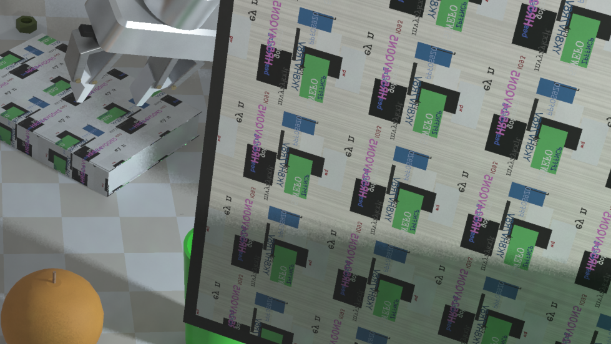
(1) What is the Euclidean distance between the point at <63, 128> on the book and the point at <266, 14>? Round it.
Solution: Straight line: 51 centimetres.
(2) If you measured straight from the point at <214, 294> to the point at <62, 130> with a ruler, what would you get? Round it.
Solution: Close to 40 centimetres.
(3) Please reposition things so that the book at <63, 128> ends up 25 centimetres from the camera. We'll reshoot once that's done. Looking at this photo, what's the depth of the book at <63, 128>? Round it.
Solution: Around 131 centimetres.
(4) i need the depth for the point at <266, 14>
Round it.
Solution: About 84 centimetres from the camera.
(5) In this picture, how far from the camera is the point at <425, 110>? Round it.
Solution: Depth: 84 centimetres.
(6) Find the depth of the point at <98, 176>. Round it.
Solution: Looks like 127 centimetres.
